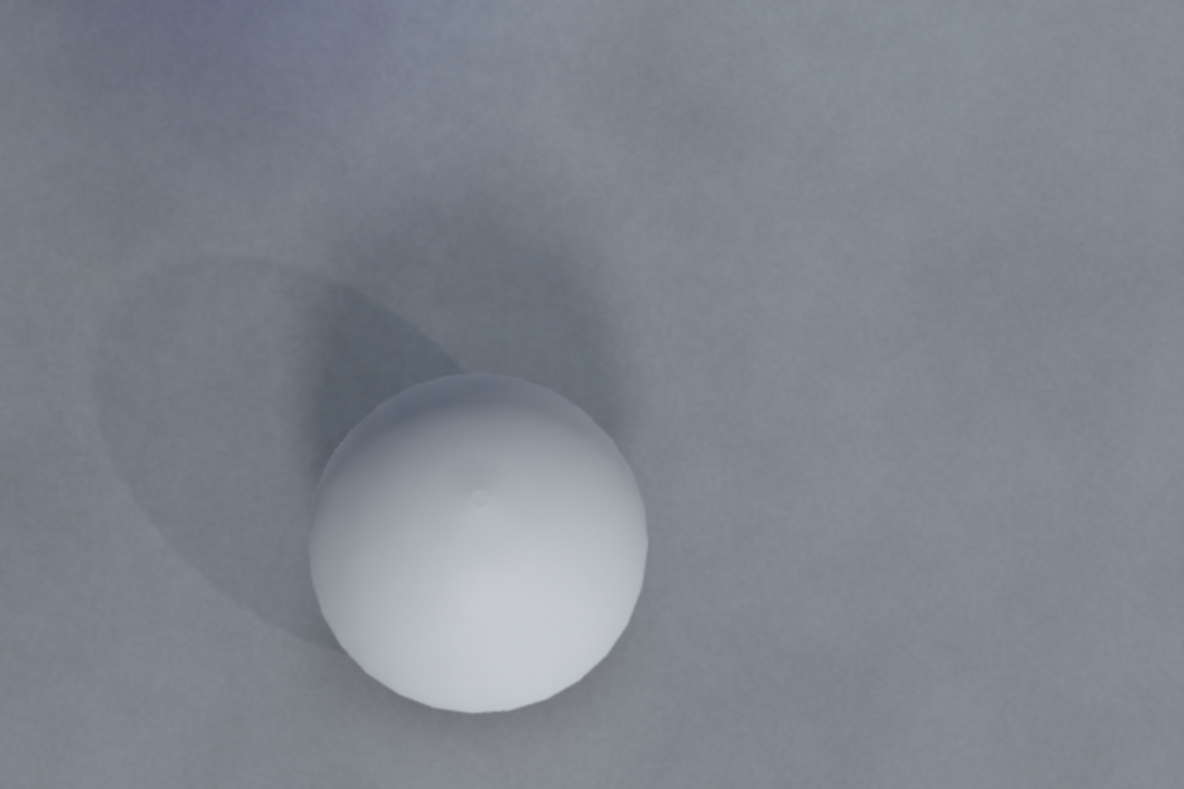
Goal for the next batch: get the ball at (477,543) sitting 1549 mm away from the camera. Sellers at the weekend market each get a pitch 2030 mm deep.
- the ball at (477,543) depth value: 508 mm
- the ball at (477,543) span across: 42 mm
